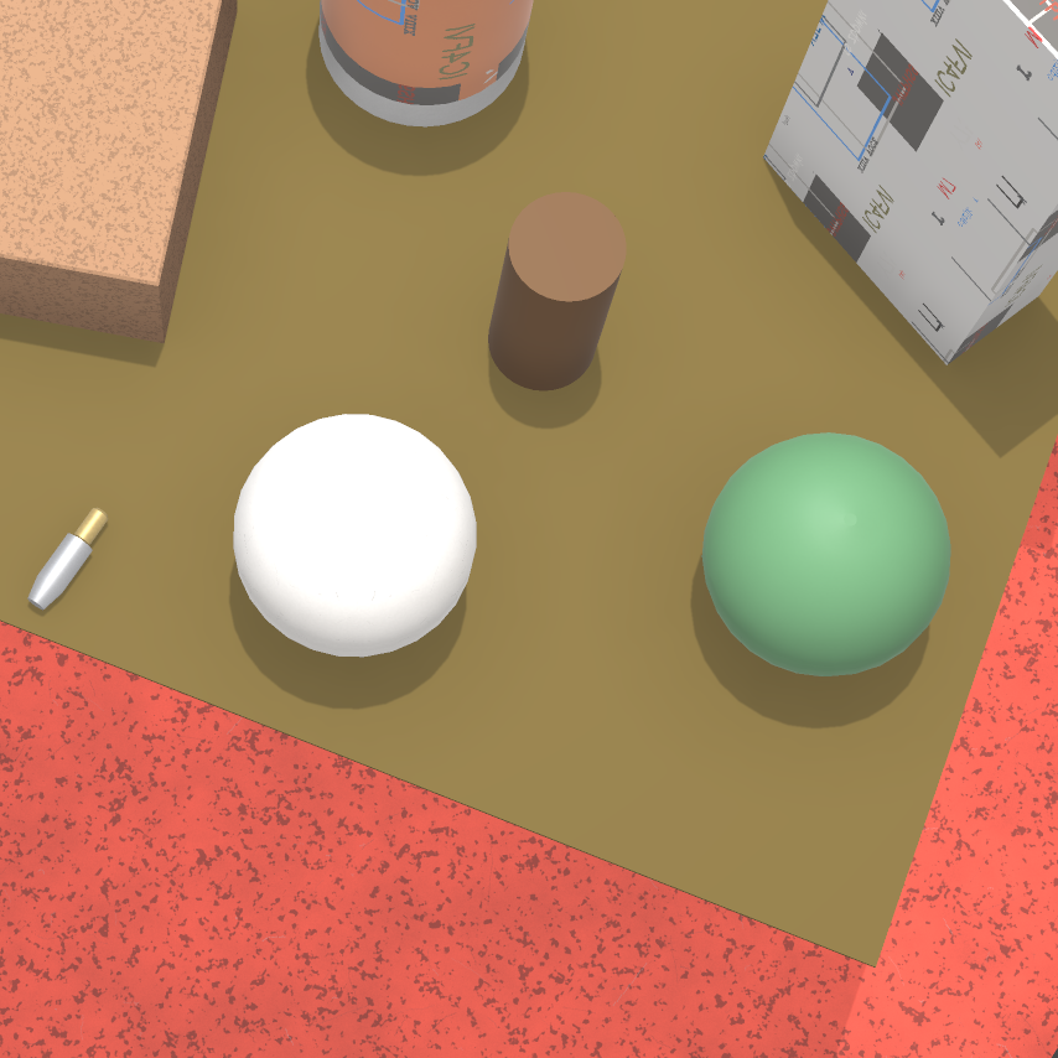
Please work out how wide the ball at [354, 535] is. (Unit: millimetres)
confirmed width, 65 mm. 65 mm
